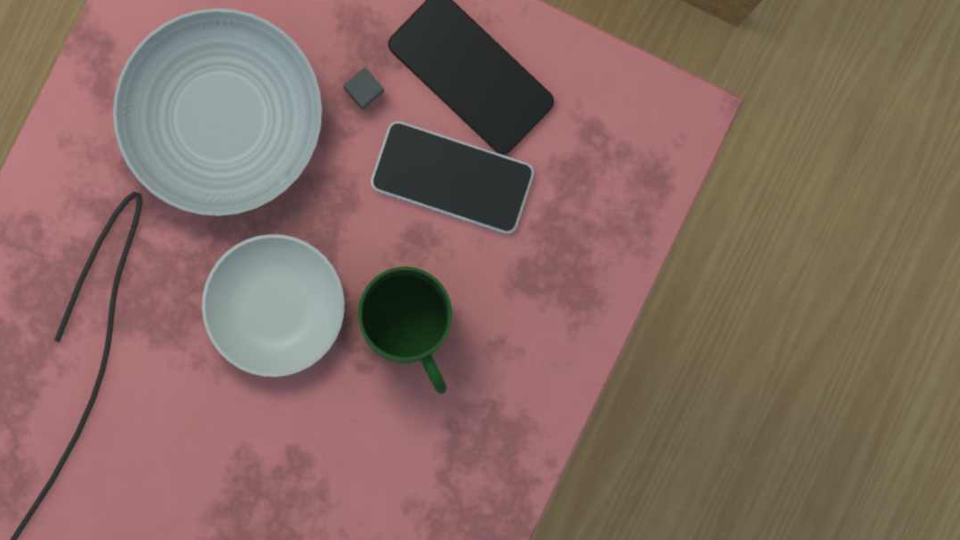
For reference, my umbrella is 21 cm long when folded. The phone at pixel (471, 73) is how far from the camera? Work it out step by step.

Physical size ≈ 7.5 cm
Edges: (443, 101), (498, 44)
Size in the image = √((498 - 443)² + (101 - 44)²) = 79 px
Focal length ≈ 2610 px
Distance from the camera = focal length × physical size / size in the image = 2610 × 7.5 / 79 = 247.8 cm
